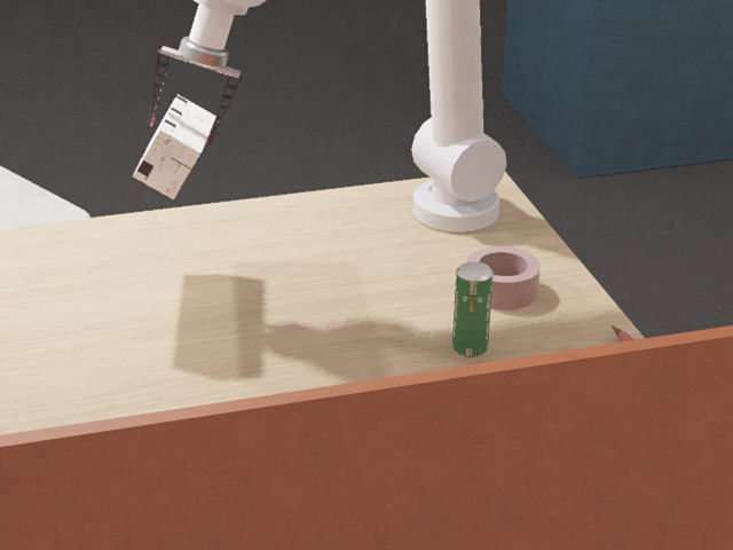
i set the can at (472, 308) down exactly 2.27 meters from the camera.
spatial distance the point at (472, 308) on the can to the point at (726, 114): 2.14 meters
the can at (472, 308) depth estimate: 2.27 meters
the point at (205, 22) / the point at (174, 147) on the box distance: 0.16 meters
